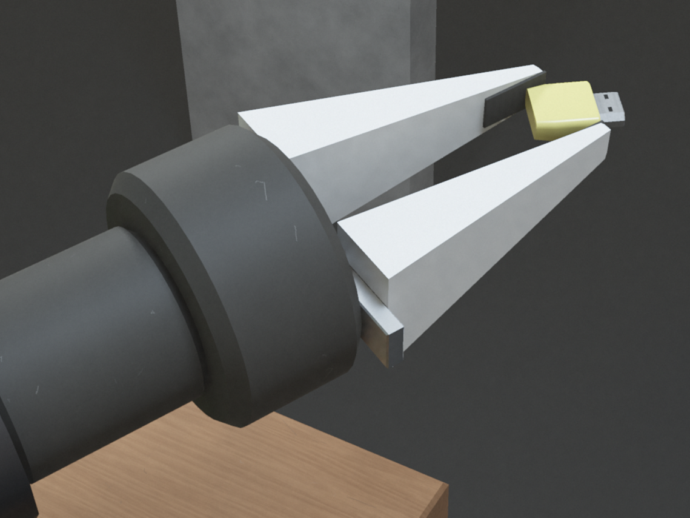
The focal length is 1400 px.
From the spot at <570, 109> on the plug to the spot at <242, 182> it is 12.7cm.
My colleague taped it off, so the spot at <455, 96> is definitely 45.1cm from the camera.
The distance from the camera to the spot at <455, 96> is 45.1cm.
